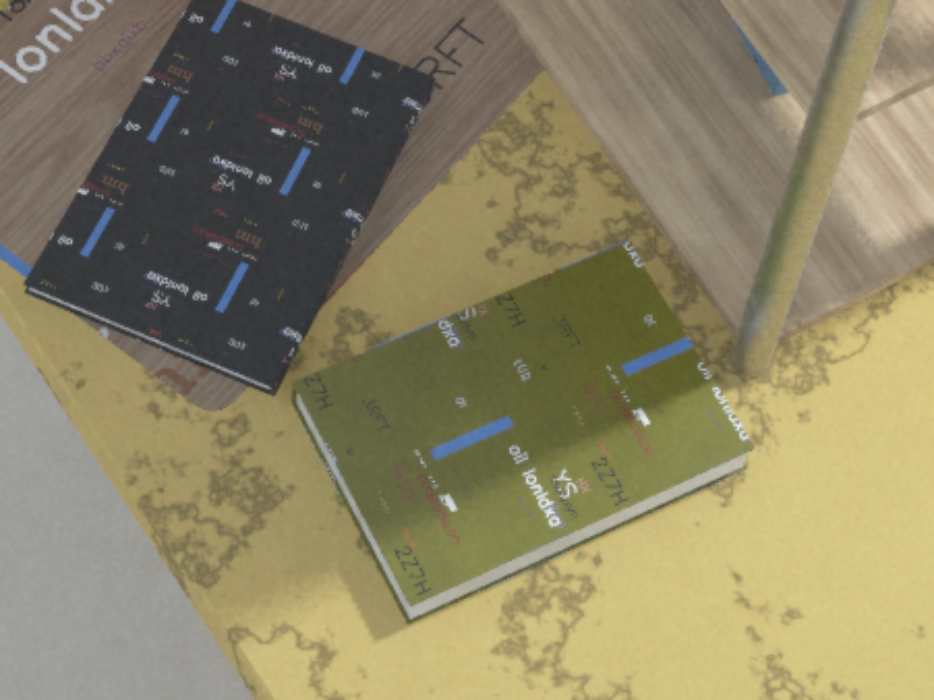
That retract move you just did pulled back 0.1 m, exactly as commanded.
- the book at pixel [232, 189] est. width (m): 0.13
